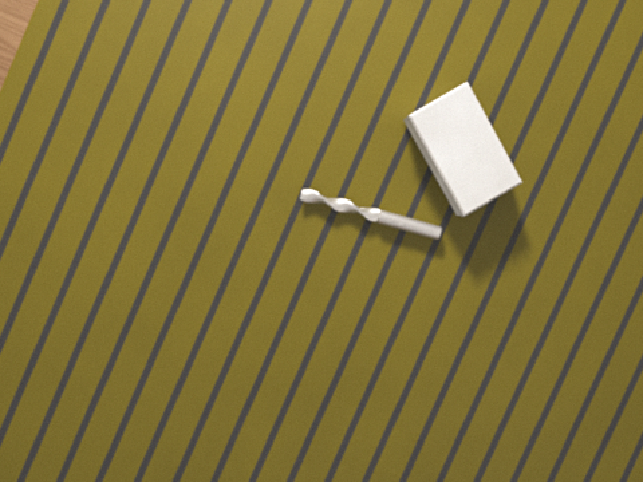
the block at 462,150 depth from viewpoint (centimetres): 38.6
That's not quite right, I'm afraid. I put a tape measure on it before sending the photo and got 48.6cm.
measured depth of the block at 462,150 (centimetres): 48.6
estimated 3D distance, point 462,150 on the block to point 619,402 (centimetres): 23.5
